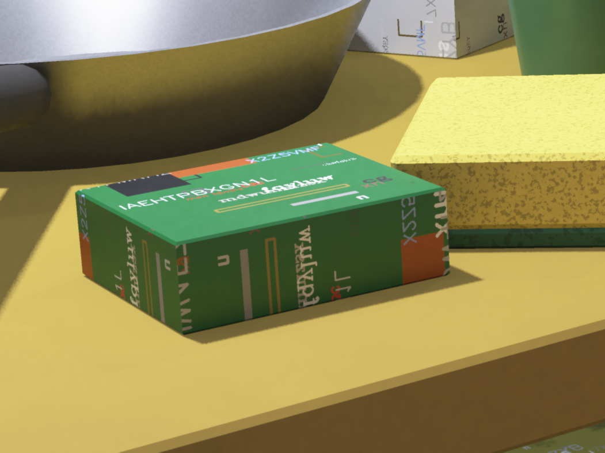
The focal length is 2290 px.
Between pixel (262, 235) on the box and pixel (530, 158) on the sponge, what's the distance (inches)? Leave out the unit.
3.8
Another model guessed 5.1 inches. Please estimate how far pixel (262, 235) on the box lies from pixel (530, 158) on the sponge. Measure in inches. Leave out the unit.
3.8
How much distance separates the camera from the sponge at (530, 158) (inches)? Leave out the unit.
27.1
